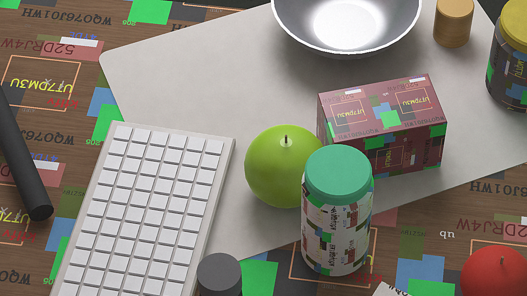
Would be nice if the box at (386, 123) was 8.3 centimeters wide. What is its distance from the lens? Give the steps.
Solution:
Real size ≈ 12.5 cm
Edges: (320, 141), (445, 118)
Size in pixels = √((445 - 320)² + (141 - 118)²) = 127 px
Focal length ≈ 1250 px
Distance = focal length × real size / size in pixels = 1250 × 12.5 / 127 = 123.0 cm
